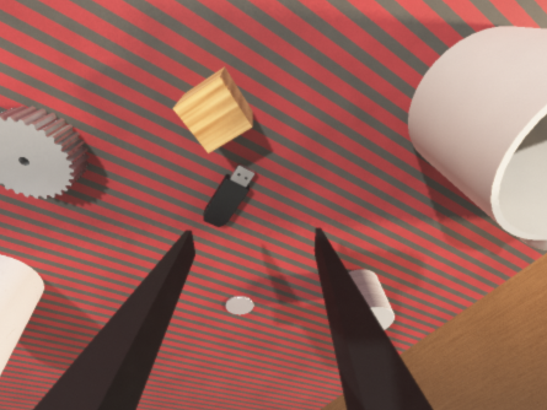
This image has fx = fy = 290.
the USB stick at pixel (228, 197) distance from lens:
0.2 m
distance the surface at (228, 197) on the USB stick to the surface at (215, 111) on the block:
0.07 m
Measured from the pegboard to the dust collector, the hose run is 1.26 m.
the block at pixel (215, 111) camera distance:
0.14 m
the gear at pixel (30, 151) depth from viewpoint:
0.16 m
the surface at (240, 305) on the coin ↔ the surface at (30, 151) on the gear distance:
0.2 m
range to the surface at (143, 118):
0.17 m
